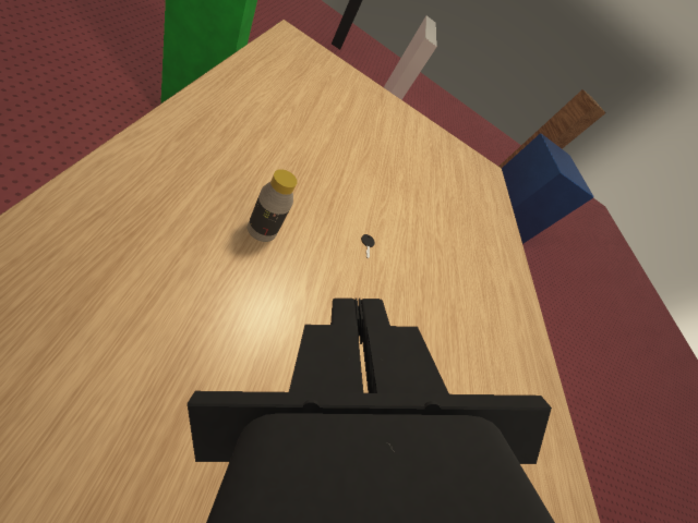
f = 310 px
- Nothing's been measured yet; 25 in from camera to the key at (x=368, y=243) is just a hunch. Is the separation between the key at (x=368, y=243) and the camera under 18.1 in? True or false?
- False
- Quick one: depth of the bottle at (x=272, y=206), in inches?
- Approx. 15.4 in
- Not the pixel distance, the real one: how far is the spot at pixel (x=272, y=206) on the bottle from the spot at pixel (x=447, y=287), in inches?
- Approx. 14.6 in
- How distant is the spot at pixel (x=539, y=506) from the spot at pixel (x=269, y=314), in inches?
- Approx. 14 in
